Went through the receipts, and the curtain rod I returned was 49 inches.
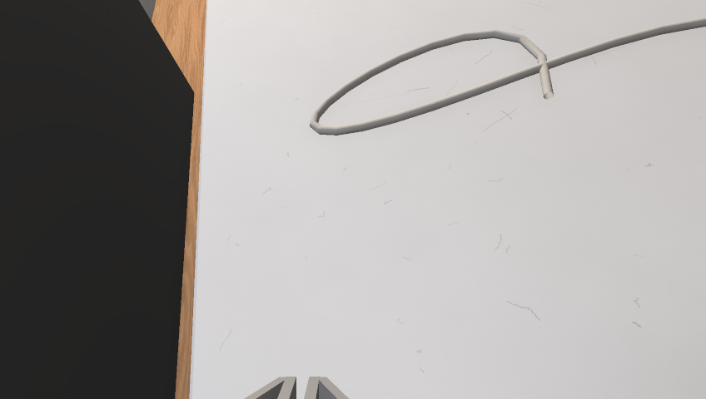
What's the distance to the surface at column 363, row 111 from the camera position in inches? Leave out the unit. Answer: 7.3
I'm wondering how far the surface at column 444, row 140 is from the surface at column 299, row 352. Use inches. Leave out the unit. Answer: 4
